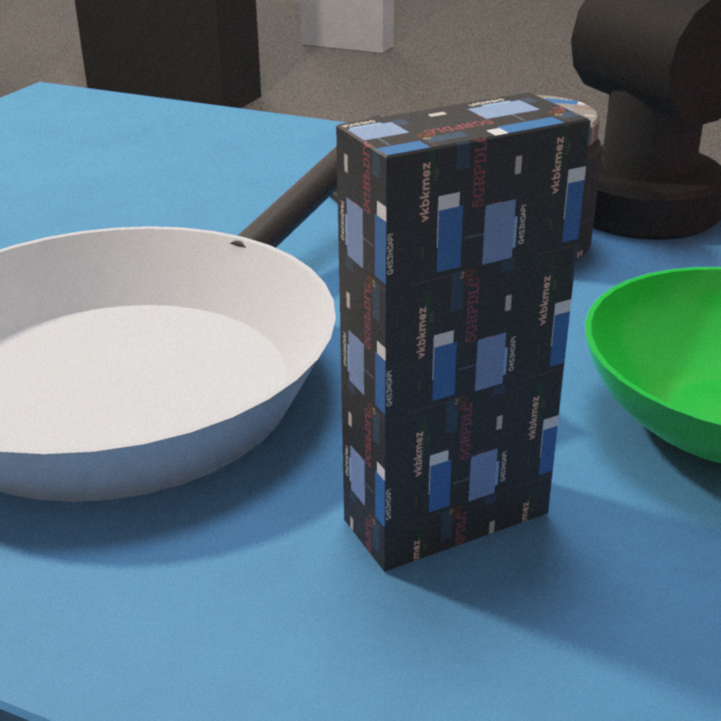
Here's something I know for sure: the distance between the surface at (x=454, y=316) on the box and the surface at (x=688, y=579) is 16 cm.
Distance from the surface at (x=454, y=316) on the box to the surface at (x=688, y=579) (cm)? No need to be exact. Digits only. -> 16
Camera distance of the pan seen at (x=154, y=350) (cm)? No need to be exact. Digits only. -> 61
